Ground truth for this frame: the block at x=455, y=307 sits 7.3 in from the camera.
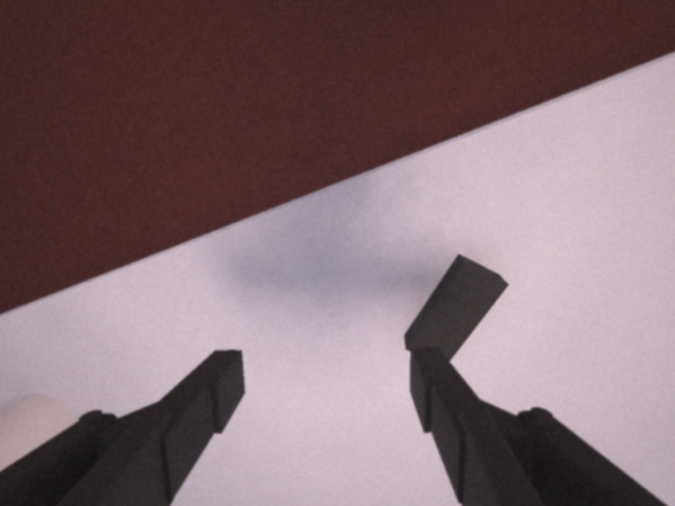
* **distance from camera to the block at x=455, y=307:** 7.3 in
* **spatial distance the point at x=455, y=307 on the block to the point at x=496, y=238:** 2 in
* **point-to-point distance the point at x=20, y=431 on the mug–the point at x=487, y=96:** 33.2 in
